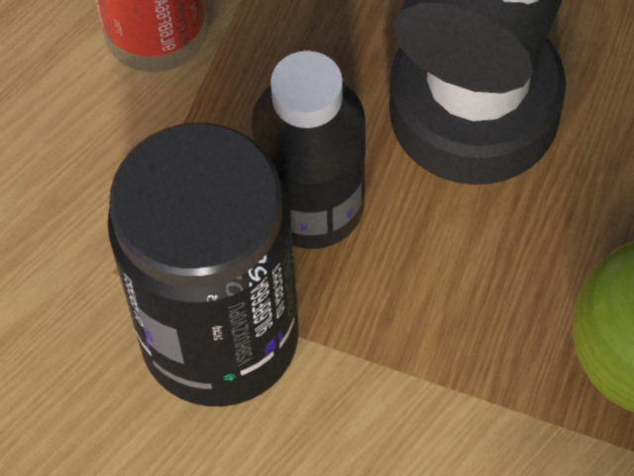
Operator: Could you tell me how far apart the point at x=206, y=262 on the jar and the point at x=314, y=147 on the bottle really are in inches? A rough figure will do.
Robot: 4in
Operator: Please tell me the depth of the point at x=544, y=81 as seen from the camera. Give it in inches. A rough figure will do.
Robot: 33in
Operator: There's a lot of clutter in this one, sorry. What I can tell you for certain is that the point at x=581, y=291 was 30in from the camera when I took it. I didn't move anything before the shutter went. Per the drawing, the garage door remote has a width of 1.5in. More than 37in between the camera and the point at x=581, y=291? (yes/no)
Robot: no
